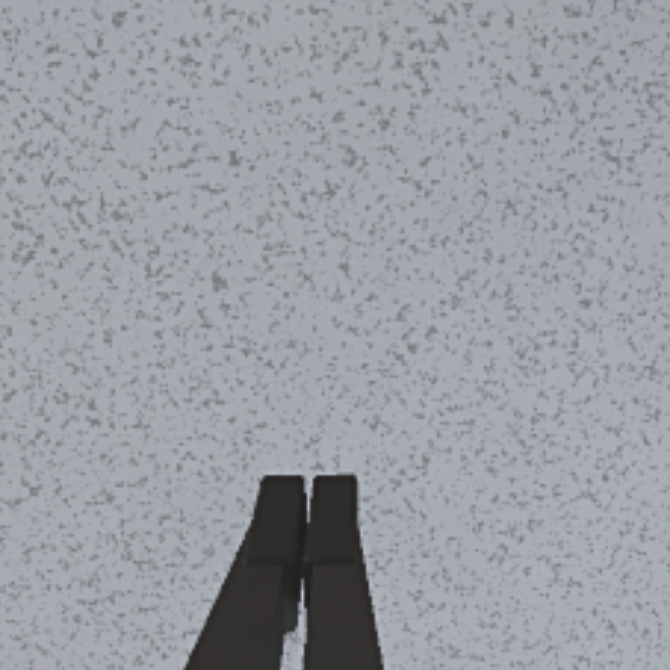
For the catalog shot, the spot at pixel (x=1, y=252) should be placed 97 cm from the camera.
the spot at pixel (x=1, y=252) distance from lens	30.5 cm
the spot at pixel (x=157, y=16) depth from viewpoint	27.3 cm
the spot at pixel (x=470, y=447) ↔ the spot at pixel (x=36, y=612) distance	19.4 cm
